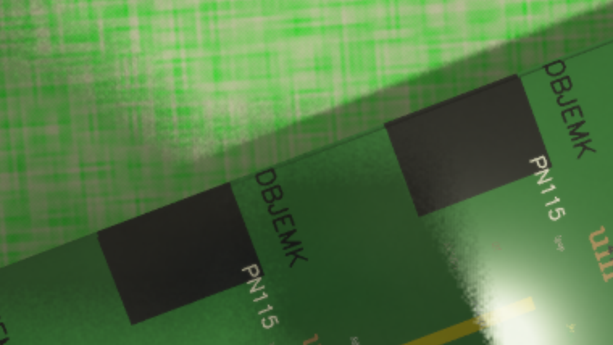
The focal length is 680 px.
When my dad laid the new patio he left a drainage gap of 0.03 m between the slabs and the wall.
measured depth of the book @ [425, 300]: 0.13 m
